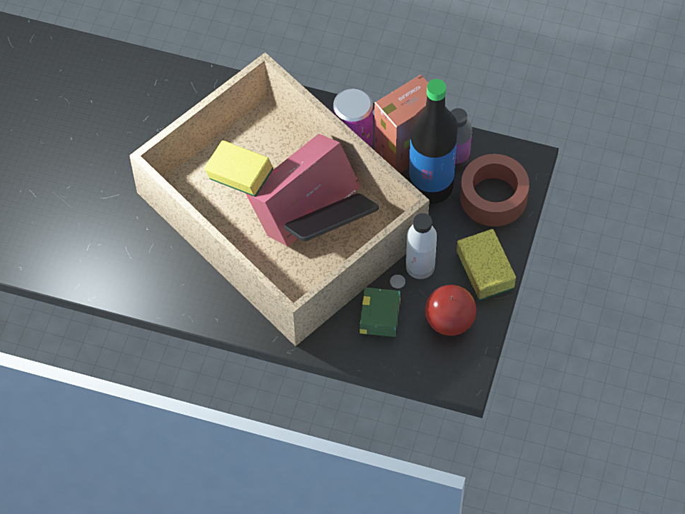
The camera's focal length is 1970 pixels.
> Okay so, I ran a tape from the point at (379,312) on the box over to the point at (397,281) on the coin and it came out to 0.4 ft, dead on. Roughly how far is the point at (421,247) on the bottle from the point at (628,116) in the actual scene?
About 5.4 ft
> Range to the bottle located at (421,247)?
About 14.4 ft
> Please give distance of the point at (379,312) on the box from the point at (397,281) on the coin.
0.4 ft
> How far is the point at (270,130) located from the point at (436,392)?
About 2.6 ft
